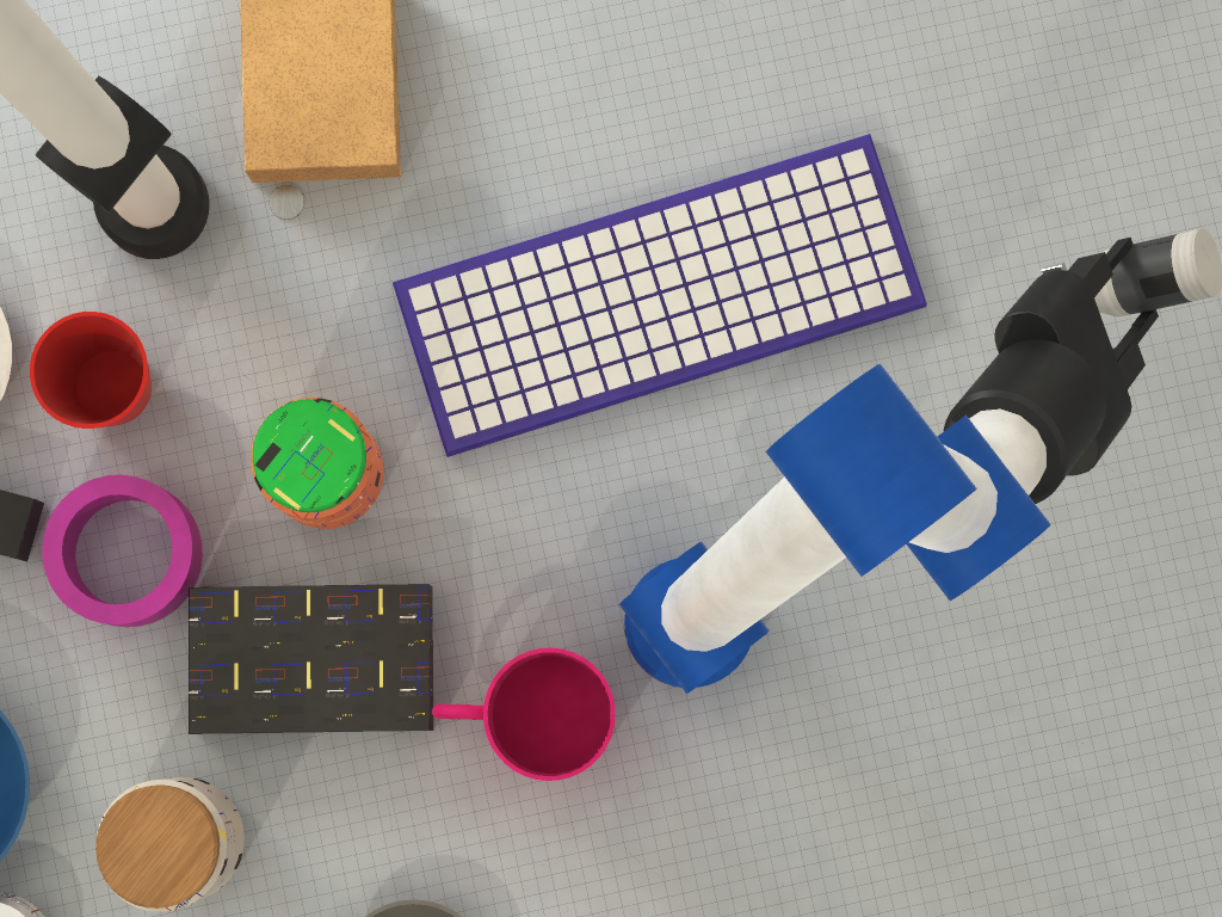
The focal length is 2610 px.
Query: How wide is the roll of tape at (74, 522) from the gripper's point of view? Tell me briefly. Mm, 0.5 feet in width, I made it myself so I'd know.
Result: 0.5 feet
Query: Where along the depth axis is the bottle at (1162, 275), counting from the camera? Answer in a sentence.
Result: It's 7.5 feet away.
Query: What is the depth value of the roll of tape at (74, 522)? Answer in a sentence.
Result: That's 8.3 feet.
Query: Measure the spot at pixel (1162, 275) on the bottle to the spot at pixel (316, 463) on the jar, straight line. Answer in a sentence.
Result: It comes to 2.6 feet.
